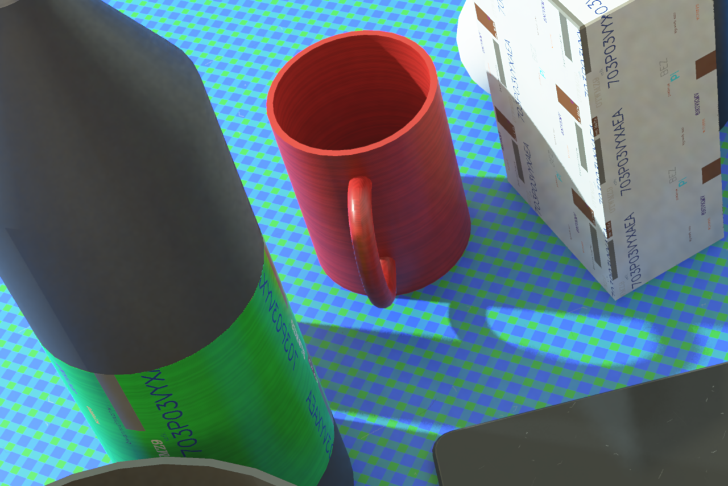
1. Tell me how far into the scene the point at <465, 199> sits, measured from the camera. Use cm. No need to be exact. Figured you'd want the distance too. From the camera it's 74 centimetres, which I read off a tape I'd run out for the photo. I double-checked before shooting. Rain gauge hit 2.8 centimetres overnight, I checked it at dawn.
74 centimetres from the camera.
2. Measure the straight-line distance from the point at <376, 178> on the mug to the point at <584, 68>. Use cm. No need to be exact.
I get 12 centimetres.
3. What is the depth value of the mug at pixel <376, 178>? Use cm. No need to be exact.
The camera is 67 centimetres from the mug at pixel <376, 178>.
